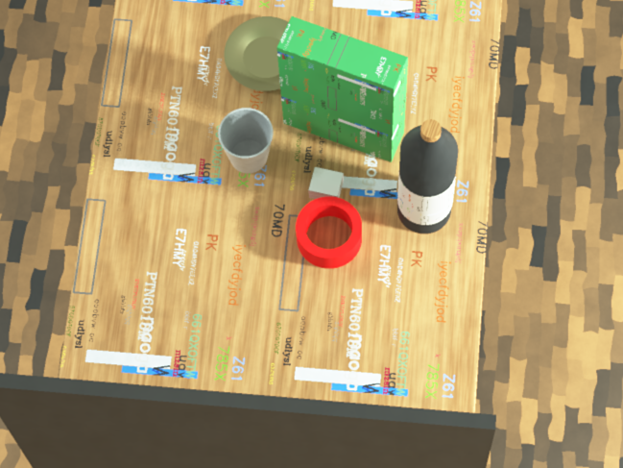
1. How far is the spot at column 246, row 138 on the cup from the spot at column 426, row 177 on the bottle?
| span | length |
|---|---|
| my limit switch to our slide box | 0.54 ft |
1.3 ft
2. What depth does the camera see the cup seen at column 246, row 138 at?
10.2 ft
